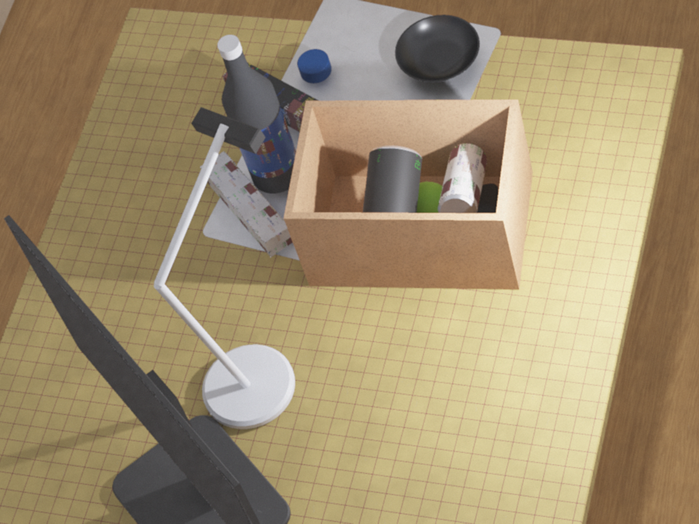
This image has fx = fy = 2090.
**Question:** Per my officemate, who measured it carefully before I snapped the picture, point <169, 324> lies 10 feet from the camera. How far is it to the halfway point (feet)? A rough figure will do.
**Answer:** That would be 5 feet.

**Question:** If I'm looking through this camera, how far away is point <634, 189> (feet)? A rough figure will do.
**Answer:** Depth: 10 feet.

